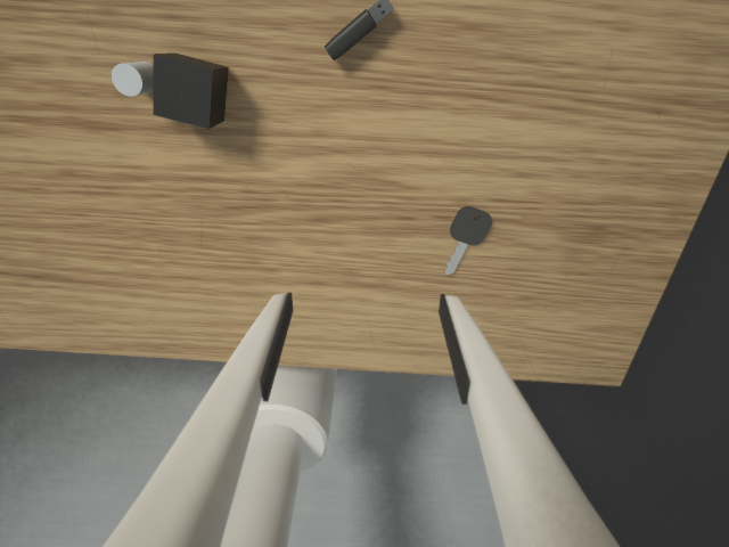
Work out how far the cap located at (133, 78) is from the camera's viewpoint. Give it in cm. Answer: 23.4
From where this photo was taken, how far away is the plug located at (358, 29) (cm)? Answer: 23.1
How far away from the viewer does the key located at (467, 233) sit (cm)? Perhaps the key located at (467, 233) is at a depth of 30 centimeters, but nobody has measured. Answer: 29.6
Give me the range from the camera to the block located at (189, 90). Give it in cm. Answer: 23.4
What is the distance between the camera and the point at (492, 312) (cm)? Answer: 33.1
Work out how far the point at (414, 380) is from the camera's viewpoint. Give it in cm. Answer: 73
